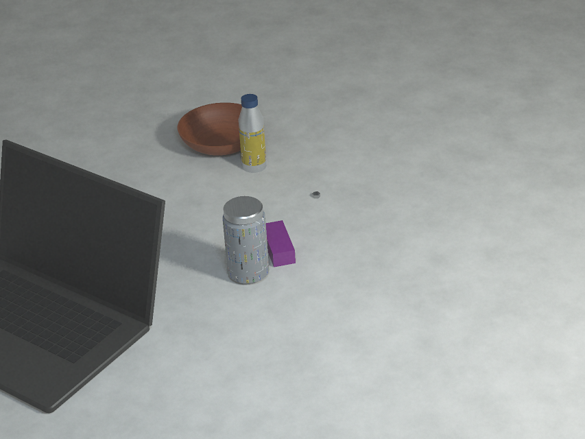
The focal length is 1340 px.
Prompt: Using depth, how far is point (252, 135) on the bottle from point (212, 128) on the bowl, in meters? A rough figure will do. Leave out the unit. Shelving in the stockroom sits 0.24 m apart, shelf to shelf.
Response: 0.2

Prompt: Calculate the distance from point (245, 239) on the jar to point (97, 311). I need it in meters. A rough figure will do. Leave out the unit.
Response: 0.3

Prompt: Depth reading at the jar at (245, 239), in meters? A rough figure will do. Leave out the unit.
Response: 2.1

